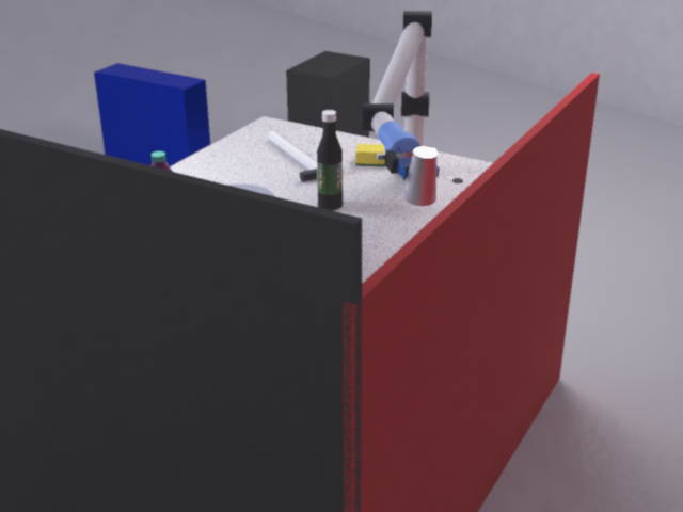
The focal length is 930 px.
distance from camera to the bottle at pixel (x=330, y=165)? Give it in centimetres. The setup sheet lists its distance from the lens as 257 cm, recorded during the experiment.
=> 257 cm
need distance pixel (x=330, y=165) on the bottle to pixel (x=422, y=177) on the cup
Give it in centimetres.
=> 43 cm
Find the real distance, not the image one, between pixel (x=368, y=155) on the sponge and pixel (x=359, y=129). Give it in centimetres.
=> 180 cm
